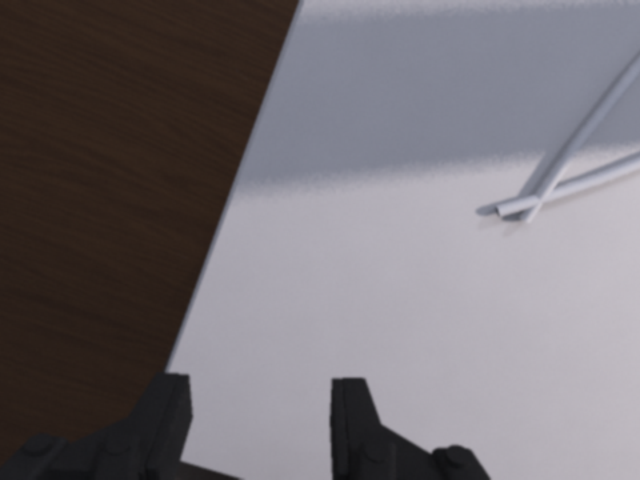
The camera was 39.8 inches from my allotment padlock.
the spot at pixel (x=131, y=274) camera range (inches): 42
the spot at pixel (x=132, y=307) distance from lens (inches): 43.3
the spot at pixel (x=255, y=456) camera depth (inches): 12.6
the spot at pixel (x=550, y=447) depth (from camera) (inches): 12.7
